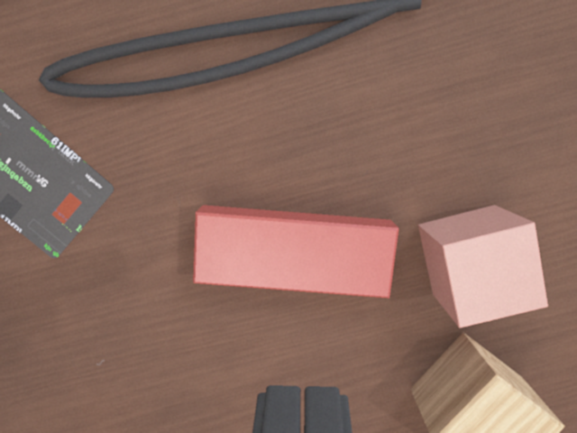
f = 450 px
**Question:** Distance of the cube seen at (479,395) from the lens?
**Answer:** 21.2 cm

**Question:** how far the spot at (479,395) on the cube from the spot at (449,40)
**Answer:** 17.1 cm

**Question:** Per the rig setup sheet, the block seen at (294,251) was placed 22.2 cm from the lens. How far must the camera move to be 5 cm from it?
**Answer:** 17.2 cm

